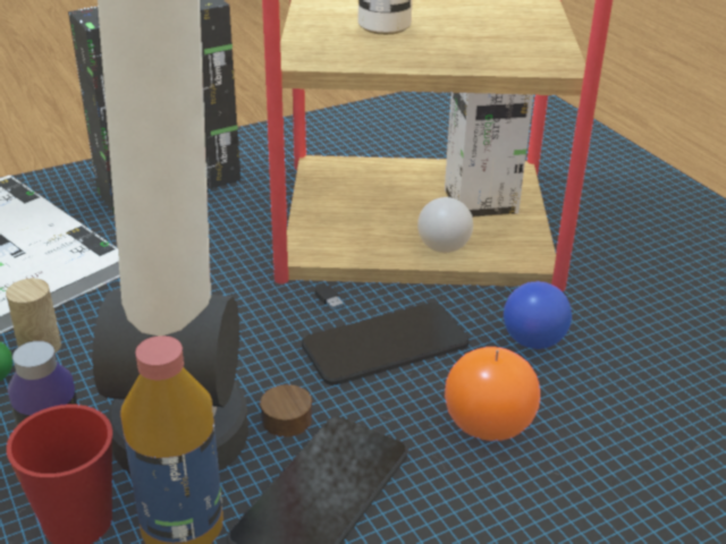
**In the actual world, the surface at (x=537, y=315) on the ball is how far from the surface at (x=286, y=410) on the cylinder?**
24.3cm

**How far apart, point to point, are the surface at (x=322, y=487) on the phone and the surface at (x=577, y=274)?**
40.1cm

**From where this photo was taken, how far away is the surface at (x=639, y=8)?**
405.3cm

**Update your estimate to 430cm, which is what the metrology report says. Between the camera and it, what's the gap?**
430cm

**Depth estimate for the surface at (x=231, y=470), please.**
83.2cm

